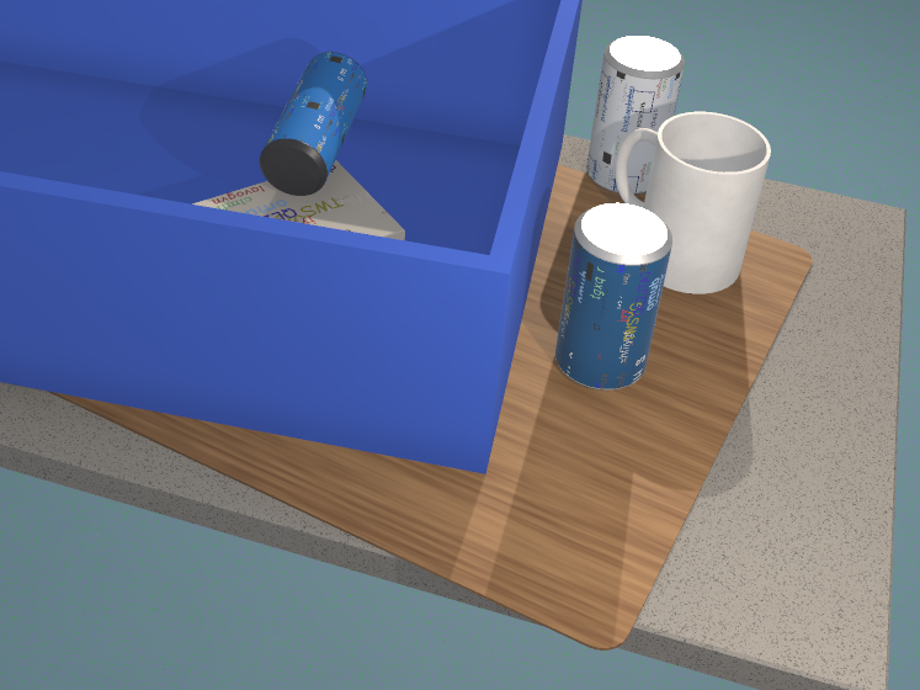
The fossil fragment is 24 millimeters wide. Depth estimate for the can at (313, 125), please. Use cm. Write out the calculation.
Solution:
Physical size ~ 5.1 cm
Endpoints: (284, 108), (344, 138)
Size in pixels = sqrt((344 - 284)**2 + (138 - 108)**2) = 67 px
Focal length ~ 1280 px
Depth = focal length * physical size / size in pixels = 1280 * 5.1 / 67 = 97.4 cm
